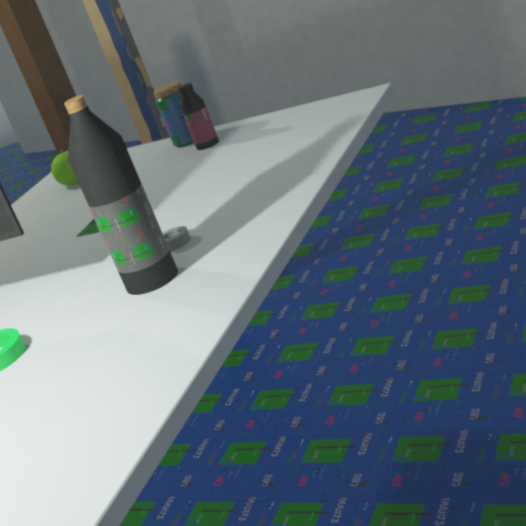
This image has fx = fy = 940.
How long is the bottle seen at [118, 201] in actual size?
about 32 cm
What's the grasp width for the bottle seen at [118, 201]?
about 9 cm
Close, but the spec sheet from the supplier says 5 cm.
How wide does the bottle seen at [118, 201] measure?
5 cm
